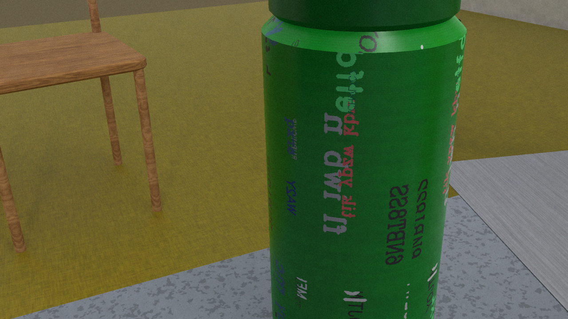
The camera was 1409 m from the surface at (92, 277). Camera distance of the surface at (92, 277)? 1409 m can't be right. It looks like about 1409 millimeters.
